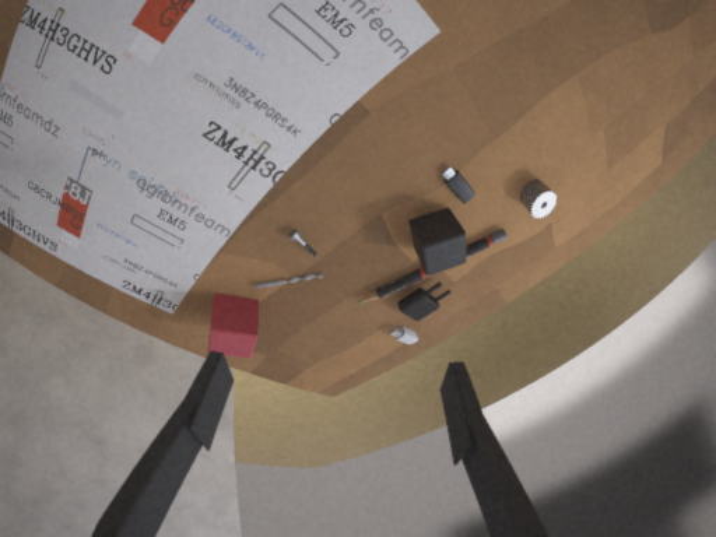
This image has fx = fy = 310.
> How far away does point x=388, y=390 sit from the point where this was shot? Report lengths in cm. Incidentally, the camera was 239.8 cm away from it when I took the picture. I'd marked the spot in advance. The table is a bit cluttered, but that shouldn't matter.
239.8
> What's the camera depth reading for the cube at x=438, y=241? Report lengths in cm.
19.8
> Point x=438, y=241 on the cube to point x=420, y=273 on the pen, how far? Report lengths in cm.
6.1
